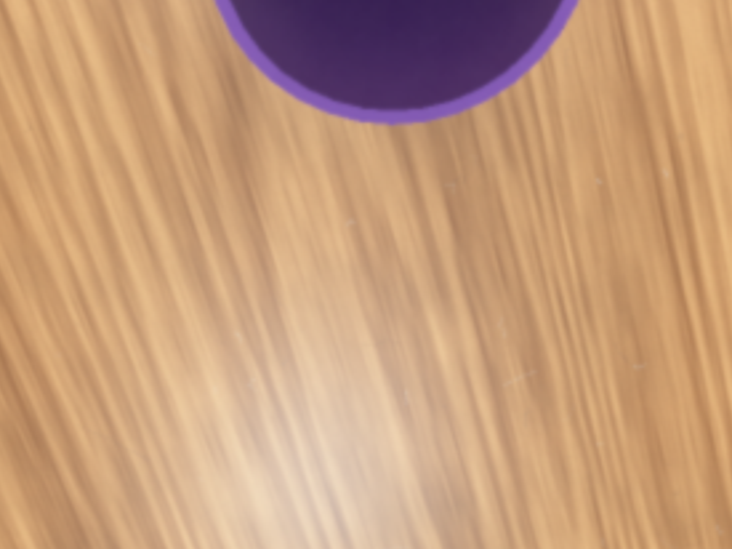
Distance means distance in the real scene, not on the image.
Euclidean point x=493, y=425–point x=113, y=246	133 mm
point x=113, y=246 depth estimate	420 mm
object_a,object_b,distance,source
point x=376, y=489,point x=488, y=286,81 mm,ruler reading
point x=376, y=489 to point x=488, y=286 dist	81 mm
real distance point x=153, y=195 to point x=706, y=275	168 mm
